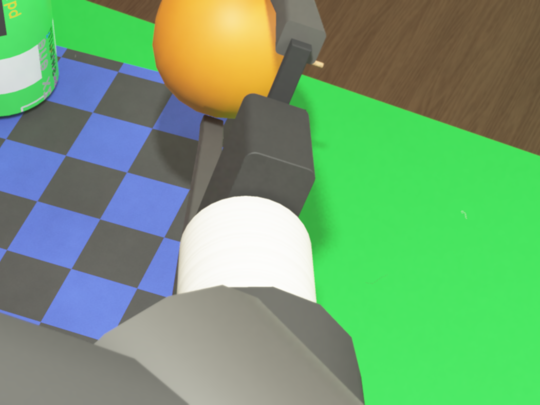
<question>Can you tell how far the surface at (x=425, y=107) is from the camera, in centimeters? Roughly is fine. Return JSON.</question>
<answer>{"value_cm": 188}</answer>
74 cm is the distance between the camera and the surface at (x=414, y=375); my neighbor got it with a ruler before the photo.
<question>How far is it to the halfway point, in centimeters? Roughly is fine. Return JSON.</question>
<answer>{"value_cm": 37}</answer>
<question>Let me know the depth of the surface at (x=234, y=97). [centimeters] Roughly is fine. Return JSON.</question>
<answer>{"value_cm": 68}</answer>
